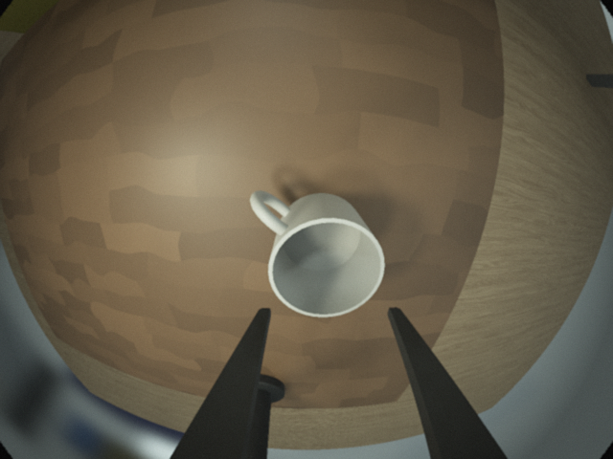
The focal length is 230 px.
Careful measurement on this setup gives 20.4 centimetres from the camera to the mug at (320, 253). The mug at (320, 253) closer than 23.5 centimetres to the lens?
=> Yes.
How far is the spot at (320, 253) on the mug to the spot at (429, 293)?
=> 13.9 centimetres.
